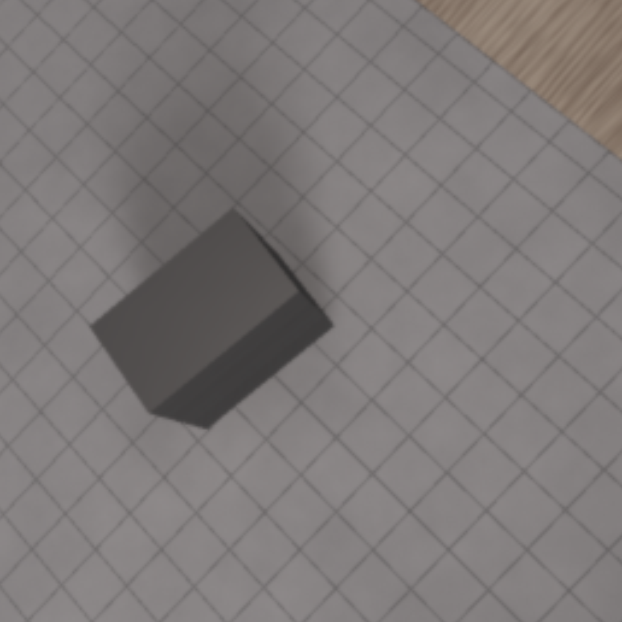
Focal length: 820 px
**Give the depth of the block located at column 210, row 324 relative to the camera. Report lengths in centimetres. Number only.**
36.6

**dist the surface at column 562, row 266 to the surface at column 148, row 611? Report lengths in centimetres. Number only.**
27

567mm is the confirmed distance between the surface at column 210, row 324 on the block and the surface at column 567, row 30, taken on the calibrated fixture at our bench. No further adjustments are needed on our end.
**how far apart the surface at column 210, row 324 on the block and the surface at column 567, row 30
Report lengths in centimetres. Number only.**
56.7

